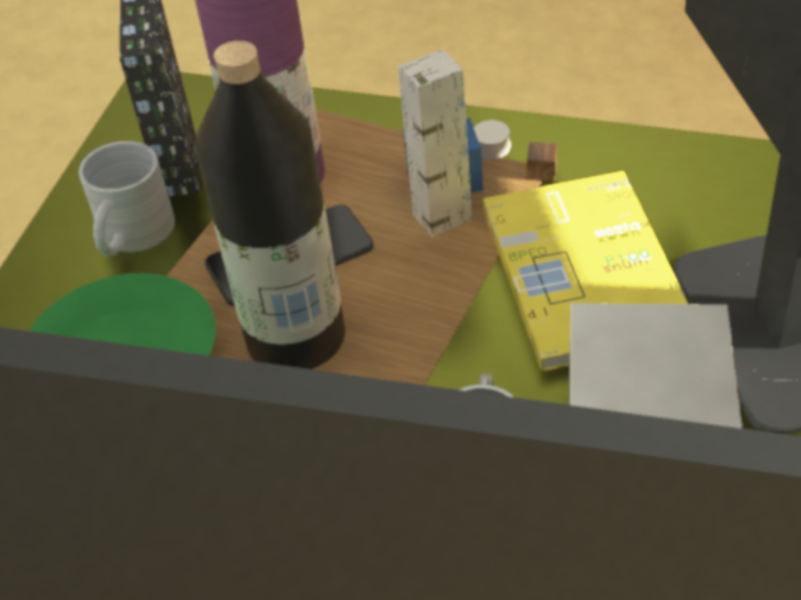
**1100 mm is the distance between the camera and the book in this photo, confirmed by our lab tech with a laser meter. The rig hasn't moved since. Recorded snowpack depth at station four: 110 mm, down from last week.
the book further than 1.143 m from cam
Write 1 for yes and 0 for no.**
0

